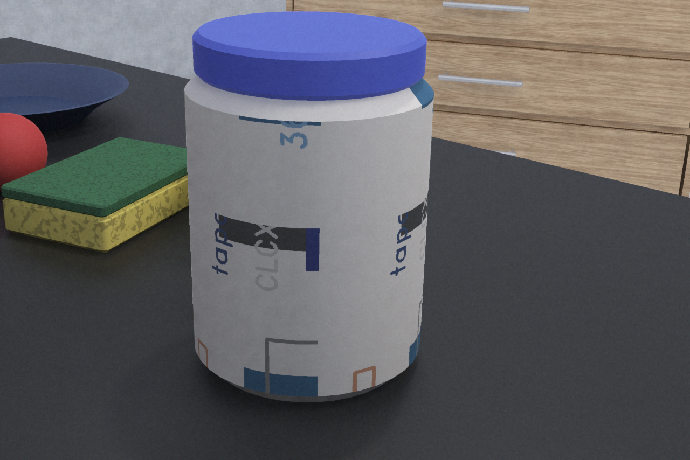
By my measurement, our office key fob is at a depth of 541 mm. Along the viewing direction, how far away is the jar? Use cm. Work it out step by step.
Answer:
Real size ≈ 8.2 cm
Edge pixels: (188, 206), (427, 206)
Apparent size = 427 - 188 = 239 px
Focal length ≈ 980 px
Distance from the camera = focal length · real size / apparent size = 980 · 8.2 / 239 = 33.6 cm
